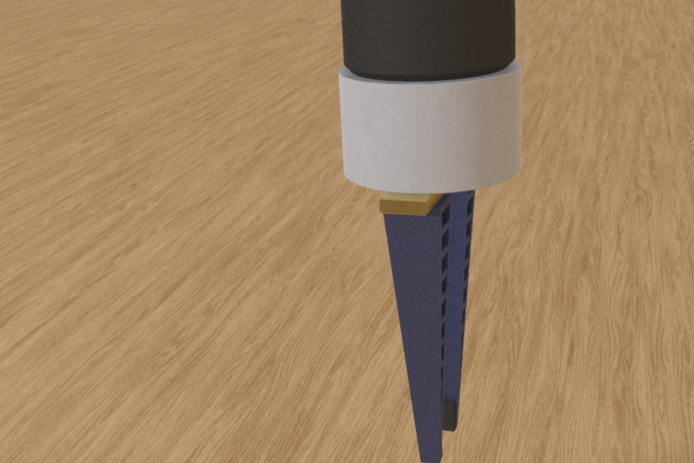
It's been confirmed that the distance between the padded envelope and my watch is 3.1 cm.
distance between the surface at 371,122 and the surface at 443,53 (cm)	3.8
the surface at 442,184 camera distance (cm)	37.5
